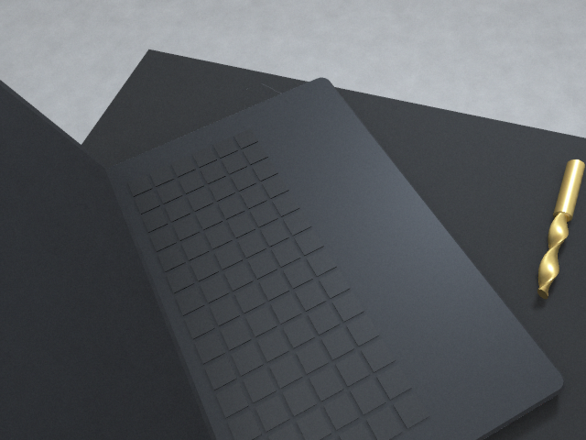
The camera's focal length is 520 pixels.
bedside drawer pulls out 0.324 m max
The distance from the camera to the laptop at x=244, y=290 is 0.364 m.
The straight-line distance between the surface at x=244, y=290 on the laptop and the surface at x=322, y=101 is 0.186 m.
